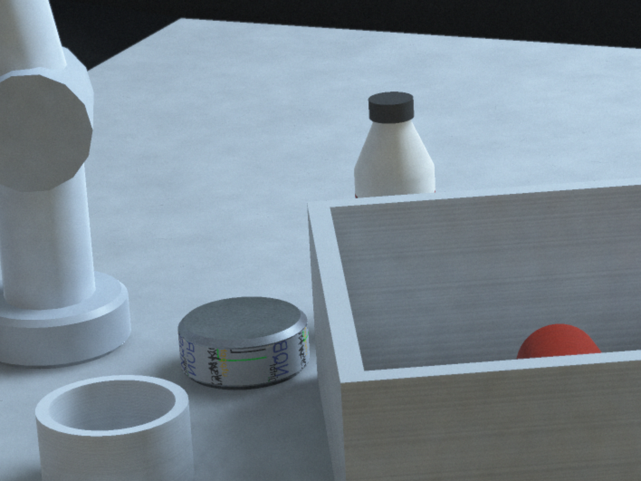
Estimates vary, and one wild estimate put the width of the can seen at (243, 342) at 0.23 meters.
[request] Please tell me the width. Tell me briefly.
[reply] The can seen at (243, 342) measures 0.08 meters across.
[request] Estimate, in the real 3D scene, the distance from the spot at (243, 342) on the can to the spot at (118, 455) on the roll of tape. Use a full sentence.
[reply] The distance from the spot at (243, 342) on the can to the spot at (118, 455) on the roll of tape is 0.18 meters.
